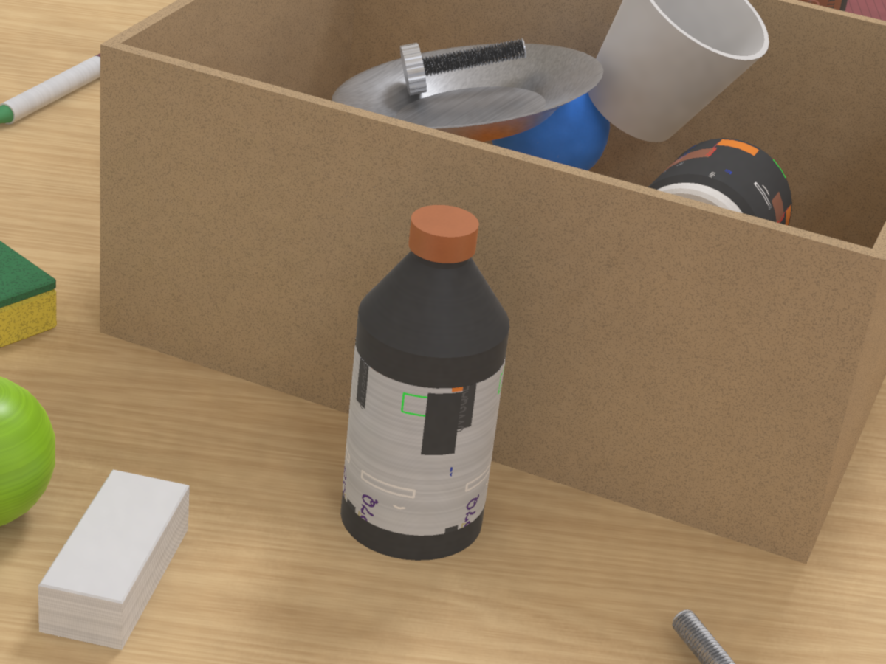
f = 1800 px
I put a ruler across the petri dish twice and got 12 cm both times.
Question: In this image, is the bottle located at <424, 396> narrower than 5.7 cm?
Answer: no

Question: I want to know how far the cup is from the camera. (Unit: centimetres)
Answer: 99.2

